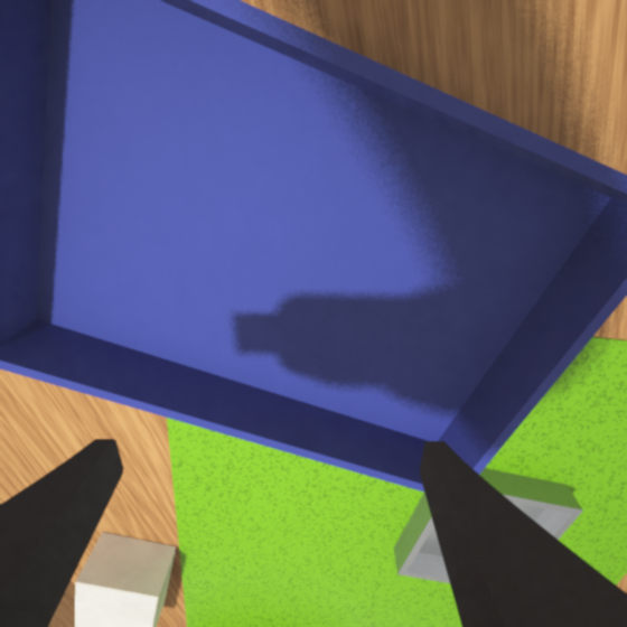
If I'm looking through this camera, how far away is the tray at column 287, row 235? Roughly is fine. 0.17 m
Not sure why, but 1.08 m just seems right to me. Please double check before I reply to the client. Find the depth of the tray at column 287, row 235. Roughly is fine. 0.17 m
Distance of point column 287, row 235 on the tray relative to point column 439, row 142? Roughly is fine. 0.07 m
